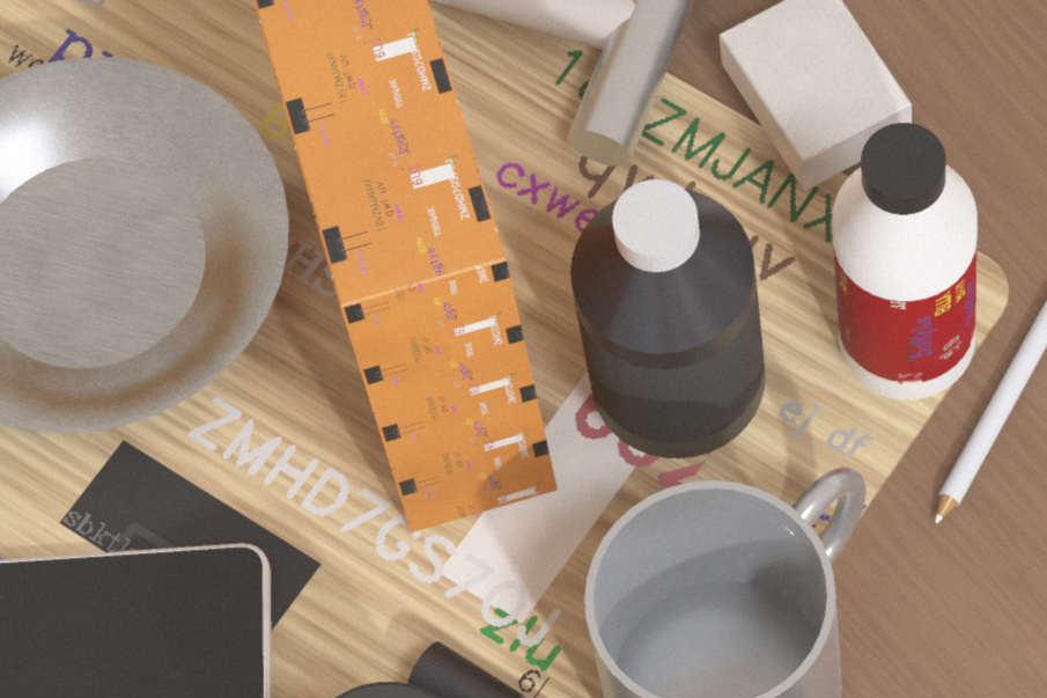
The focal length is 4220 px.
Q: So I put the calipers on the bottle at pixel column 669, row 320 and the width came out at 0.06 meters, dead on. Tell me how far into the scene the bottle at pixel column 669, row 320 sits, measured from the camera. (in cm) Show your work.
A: Physical span = 6.0 cm, as given
Edge pixels: (580, 328), (758, 309)
Span in the image = sqrt((758 - 580)**2 + (328 - 309)**2) = 179 px
Depth = focal length * physical span / span in the image = 4220 * 6.0 / 179 = 141.5 cm
